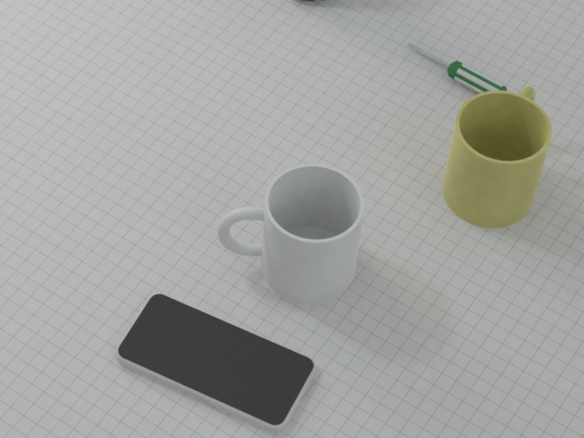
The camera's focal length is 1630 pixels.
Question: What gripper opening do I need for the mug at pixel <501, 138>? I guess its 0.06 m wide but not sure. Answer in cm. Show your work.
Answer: Distance from the camera ≈ 133.6 cm
Opposite edges: (450, 145), (543, 164)
Size in pixels = √((543 − 450)² + (164 − 145)²) = 95 px
Real size = distance from the camera × size in pixels ÷ focal length = 133.6 × 95 ÷ 1630 = 7.8 cm
